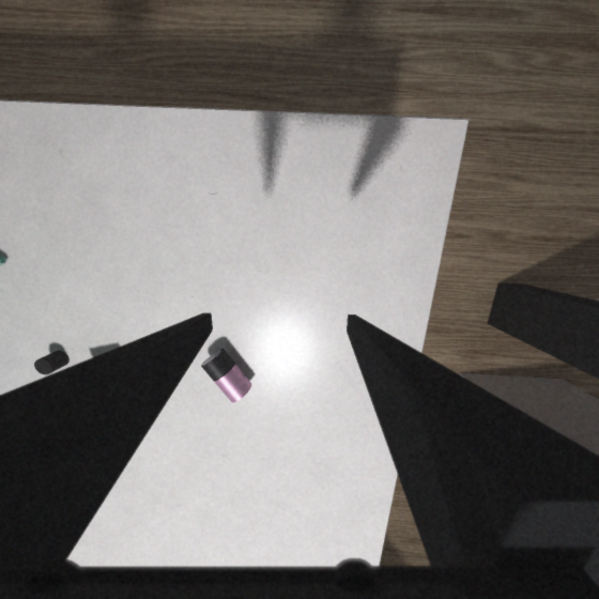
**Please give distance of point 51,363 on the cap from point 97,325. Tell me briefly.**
Straight-line distance, point 51,363 on the cap to point 97,325: 2.8 inches.

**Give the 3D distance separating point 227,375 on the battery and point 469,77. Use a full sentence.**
The 3D distance between point 227,375 on the battery and point 469,77 comes to 55 inches.

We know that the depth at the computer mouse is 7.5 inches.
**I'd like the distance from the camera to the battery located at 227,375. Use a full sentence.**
The battery located at 227,375 is at a depth of 11.4 inches.

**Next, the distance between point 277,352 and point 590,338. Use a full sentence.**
The segment joining point 277,352 and point 590,338 has a length of 42.1 inches.

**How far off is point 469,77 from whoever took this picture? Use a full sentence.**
The distance between the lens and point 469,77 is 37.3 inches.

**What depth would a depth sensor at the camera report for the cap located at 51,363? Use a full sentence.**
The distance from the camera to the cap located at 51,363 is 12 inches.

